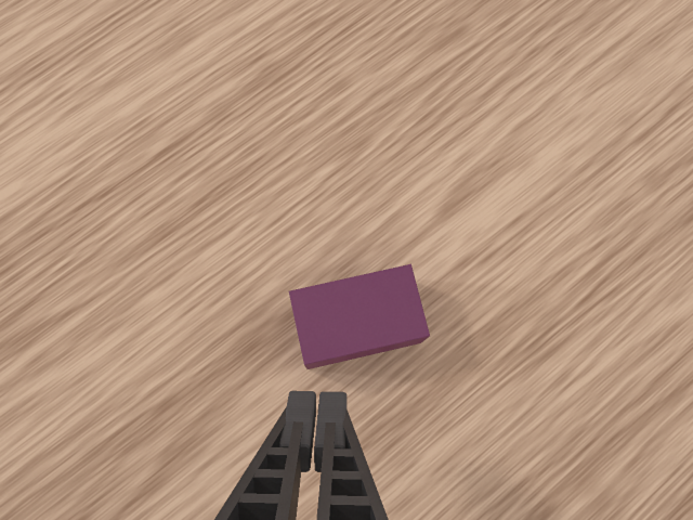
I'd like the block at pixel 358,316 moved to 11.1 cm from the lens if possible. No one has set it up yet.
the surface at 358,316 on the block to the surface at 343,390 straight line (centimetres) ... 3.7
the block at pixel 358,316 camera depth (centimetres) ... 22.5
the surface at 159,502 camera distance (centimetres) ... 23.3
